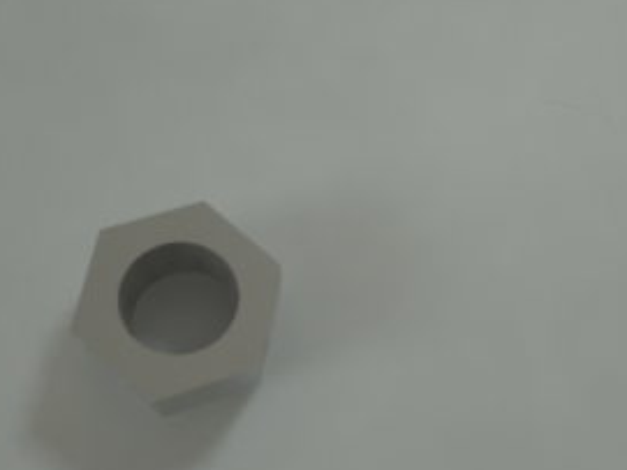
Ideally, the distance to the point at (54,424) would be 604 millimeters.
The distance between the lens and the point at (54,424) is 192 millimeters.
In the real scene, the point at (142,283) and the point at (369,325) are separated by 53 millimeters, point to point.
